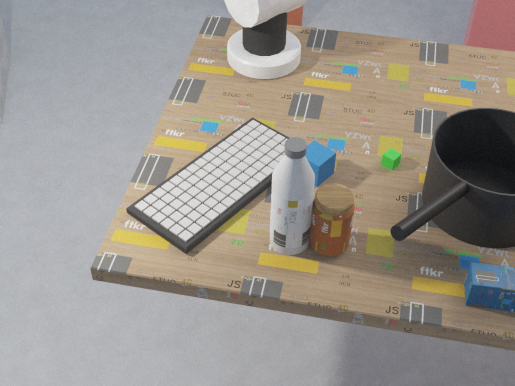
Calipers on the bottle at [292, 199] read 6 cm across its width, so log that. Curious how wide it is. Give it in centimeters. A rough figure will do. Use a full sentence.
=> The bottle at [292, 199] has a width of 6 cm.
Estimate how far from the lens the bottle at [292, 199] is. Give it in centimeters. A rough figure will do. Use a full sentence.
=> In camera coordinates, the bottle at [292, 199] has a depth of 107 cm.
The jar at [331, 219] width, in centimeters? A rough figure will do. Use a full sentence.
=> The true width of the jar at [331, 219] is 6 cm.
